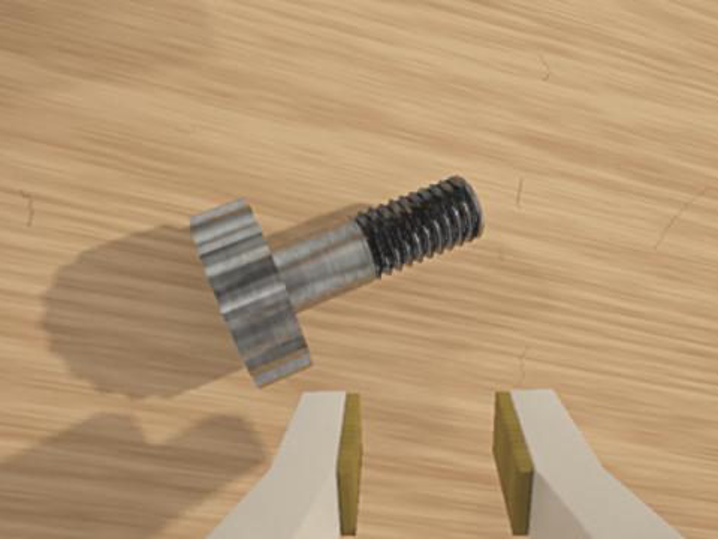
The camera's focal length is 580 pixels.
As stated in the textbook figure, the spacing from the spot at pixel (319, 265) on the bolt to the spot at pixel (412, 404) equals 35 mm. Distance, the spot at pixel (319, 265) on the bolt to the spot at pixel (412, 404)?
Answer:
35 mm
